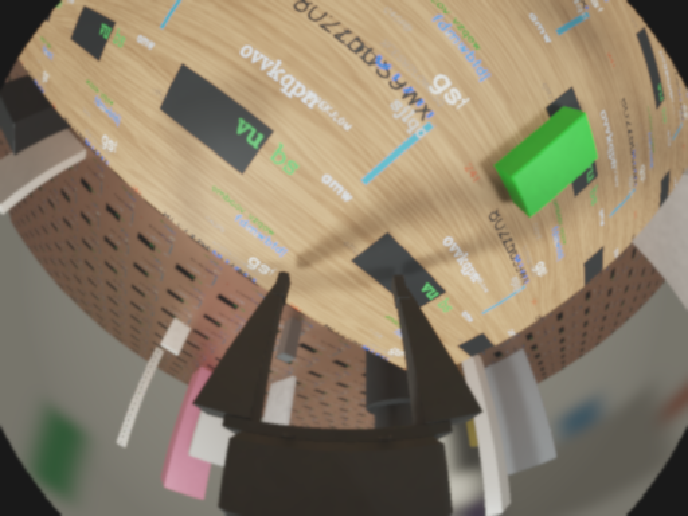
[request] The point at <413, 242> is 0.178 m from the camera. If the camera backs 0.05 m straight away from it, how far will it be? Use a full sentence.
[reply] Going by the figure you gave, it's 0.228 m.
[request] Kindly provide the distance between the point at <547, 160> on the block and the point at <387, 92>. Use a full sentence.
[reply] The distance from the point at <547, 160> on the block to the point at <387, 92> is 0.11 m.
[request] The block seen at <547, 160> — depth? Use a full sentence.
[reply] The distance between the lens and the block seen at <547, 160> is 0.103 m.
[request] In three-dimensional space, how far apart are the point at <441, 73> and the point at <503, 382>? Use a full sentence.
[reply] The distance from the point at <441, 73> to the point at <503, 382> is 3.351 m.
